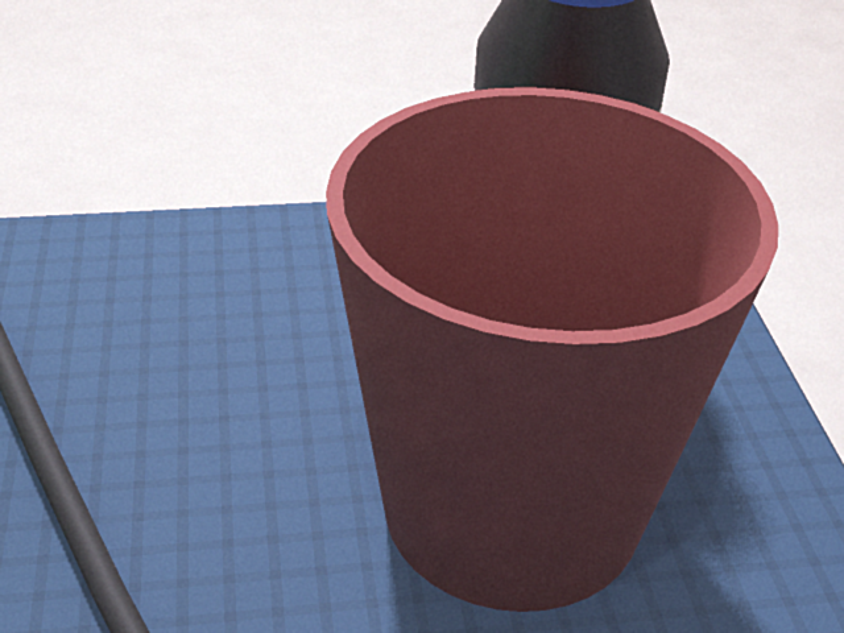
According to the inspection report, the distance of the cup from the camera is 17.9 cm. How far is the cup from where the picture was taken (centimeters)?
17.9
